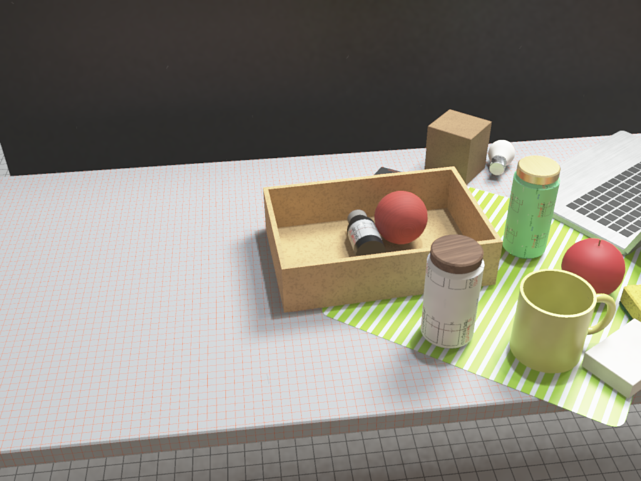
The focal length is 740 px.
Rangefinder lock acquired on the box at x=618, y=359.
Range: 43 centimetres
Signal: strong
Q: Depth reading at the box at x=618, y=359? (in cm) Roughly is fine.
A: 43 centimetres.
